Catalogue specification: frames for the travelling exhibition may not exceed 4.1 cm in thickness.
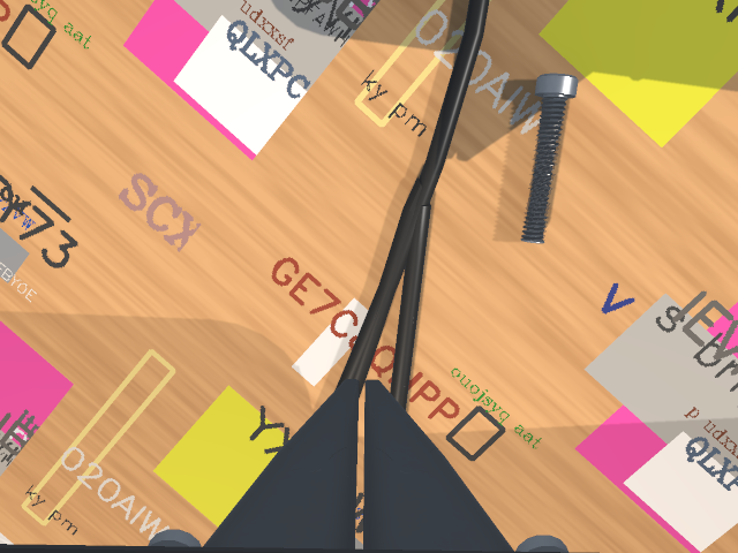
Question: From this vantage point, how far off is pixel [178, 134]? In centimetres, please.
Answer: 14.9

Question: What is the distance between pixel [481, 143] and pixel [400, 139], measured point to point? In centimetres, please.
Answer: 2

